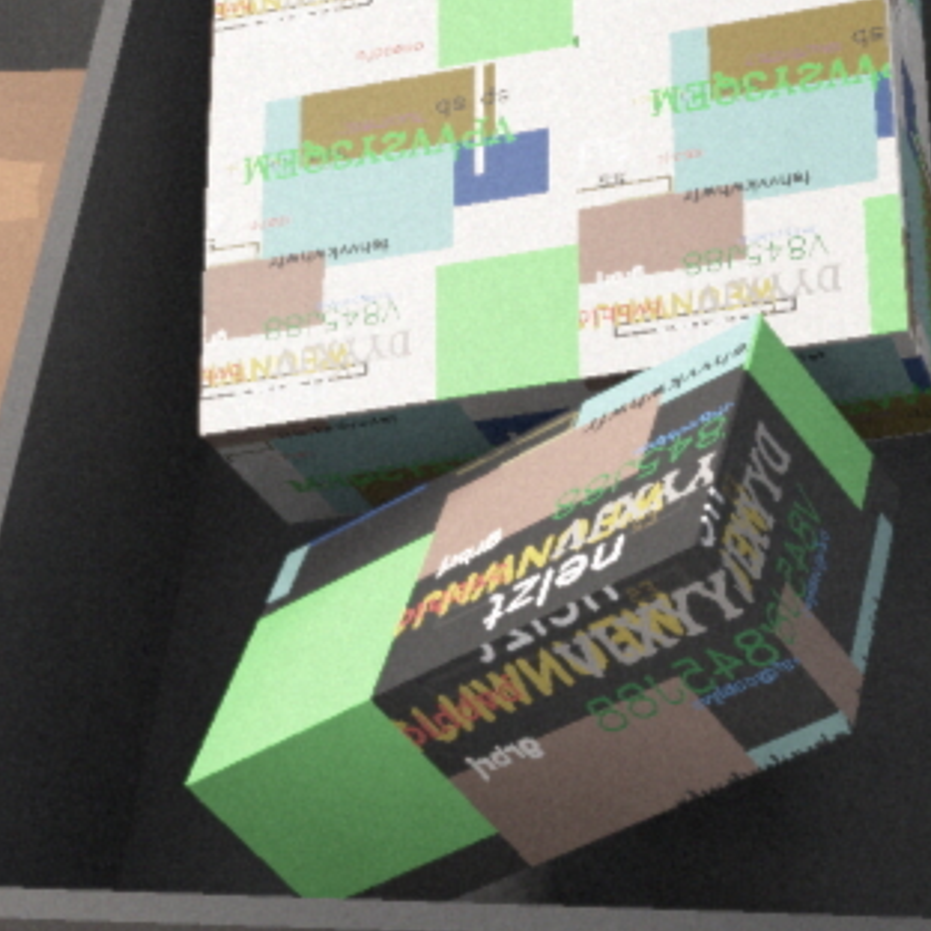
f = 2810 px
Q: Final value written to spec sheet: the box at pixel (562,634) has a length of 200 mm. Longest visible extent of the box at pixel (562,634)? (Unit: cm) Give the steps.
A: Physical size ≈ 20.0 cm (as stated)
No estimate is needed, so the answer is 20.0 cm.
